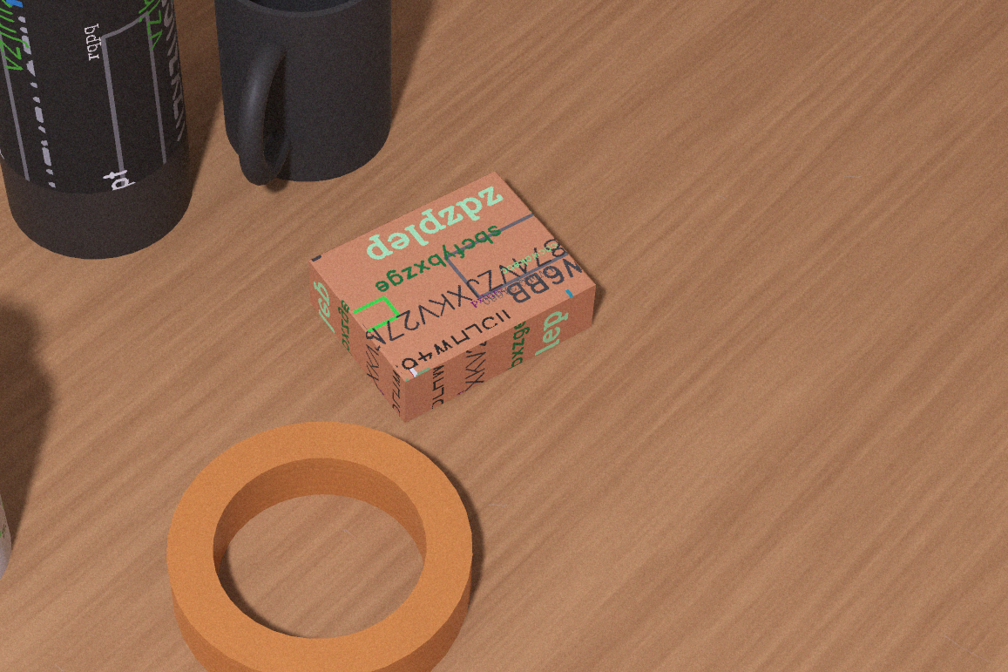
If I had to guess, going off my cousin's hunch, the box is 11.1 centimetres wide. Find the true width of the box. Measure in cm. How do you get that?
Distance from the camera ~ 87.7 cm
Opposite edges: (346, 347), (555, 239)
Span in pixels = sqrt((555 - 346)**2 + (347 - 239)**2) = 235 px
Focal length ~ 2250 px
True span = distance from the camera * span in pixels / focal length = 87.7 * 235 / 2250 = 9.2 cm
